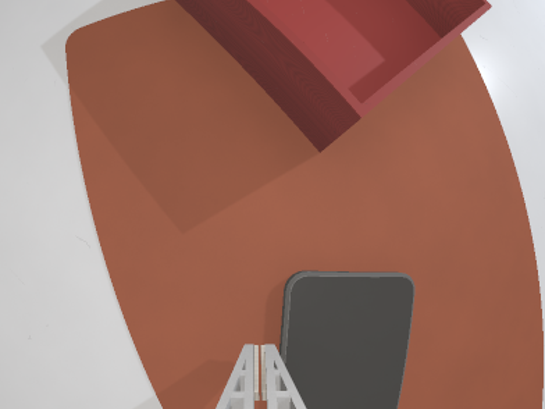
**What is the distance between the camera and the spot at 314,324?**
0.14 m

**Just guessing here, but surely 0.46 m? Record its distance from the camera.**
0.14 m

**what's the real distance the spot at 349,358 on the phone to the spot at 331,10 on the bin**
0.19 m

